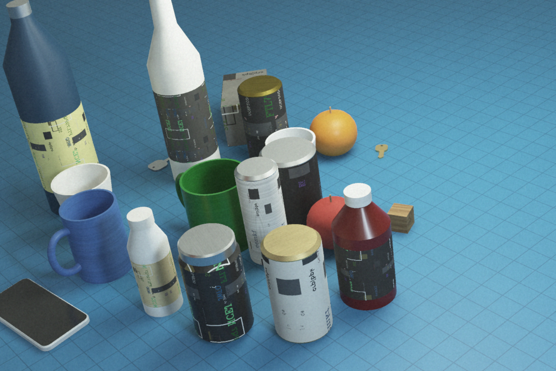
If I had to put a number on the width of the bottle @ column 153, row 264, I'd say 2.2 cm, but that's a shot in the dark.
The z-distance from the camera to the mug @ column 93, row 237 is 110.3 cm.
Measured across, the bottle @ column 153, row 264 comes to 4.8 cm.
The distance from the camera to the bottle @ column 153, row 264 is 102.4 cm.
